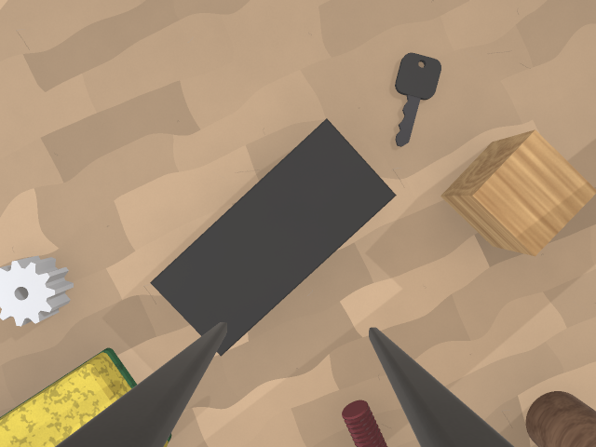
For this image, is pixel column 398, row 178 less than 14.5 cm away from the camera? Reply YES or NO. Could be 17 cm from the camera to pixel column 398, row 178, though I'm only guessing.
NO

